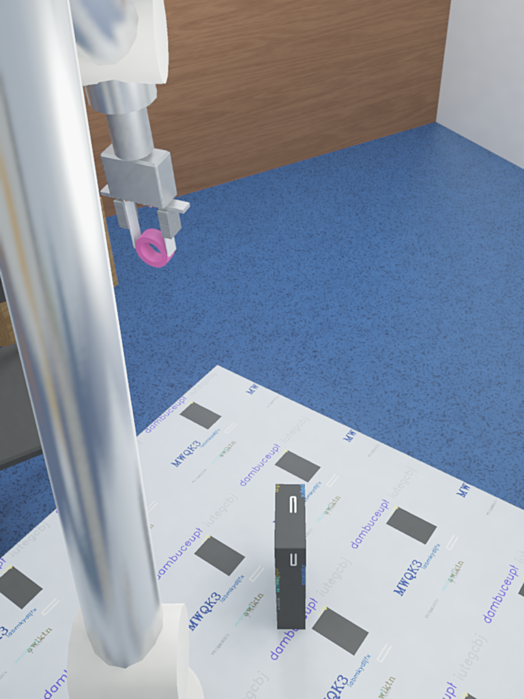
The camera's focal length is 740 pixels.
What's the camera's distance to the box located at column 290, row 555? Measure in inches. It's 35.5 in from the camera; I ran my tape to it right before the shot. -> 35.5 in
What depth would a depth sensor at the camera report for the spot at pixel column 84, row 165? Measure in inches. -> about 20.4 in
